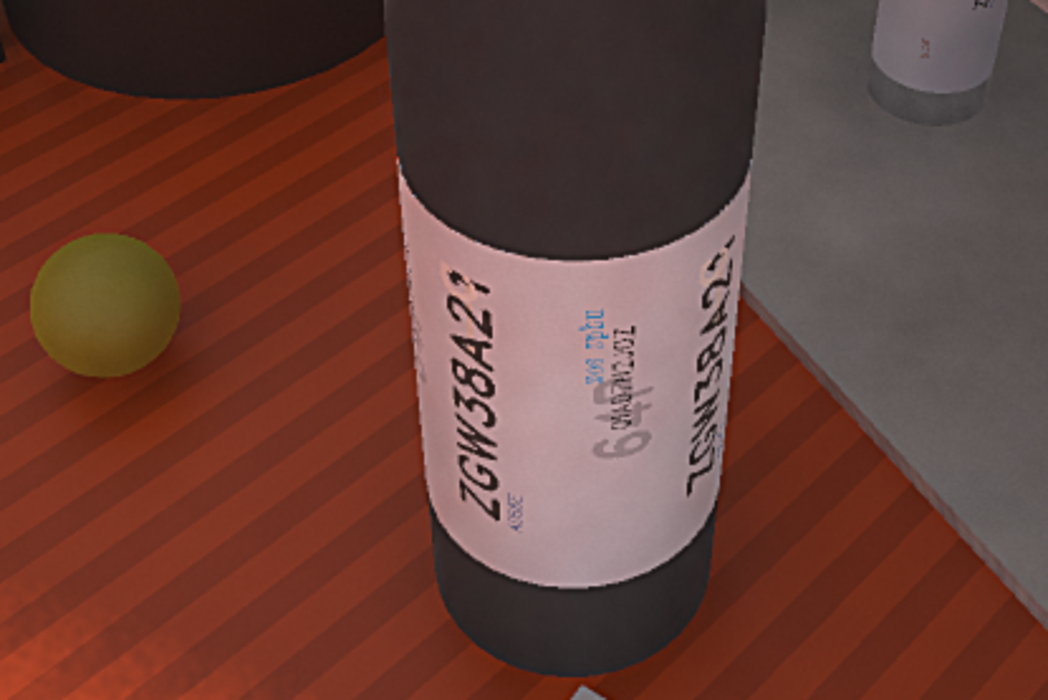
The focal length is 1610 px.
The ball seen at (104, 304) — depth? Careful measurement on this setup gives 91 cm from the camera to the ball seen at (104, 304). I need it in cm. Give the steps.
Depth = 91.0 cm, as given
No estimate is needed, so the answer is 91.0 cm.
